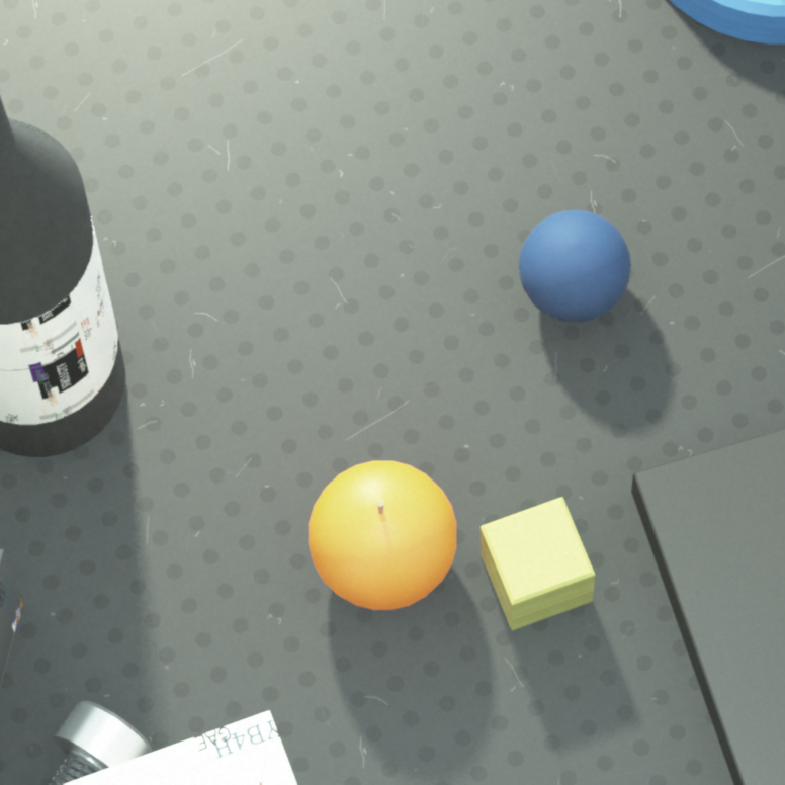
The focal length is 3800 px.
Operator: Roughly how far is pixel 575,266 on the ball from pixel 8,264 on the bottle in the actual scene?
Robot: About 28 cm.
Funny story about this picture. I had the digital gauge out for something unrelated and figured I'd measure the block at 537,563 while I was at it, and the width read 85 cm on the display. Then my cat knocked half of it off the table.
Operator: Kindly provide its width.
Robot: 85 cm can't be right. It looks like about 4 cm.
